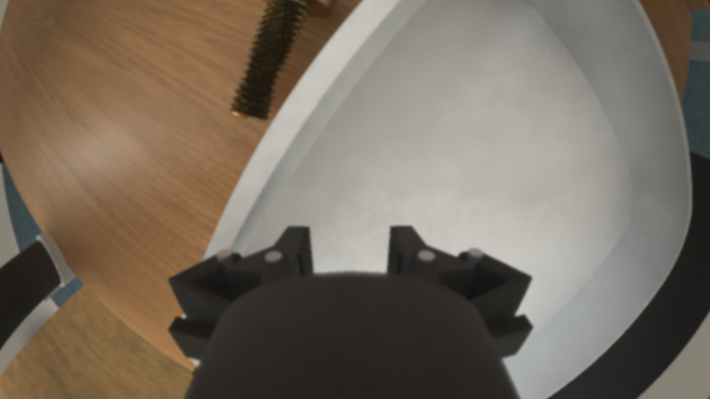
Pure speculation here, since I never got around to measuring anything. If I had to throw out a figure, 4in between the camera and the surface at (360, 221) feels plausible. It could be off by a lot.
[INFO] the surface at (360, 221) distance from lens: 5in
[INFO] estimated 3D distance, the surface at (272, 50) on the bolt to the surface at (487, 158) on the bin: 5in
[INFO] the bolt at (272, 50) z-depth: 4in
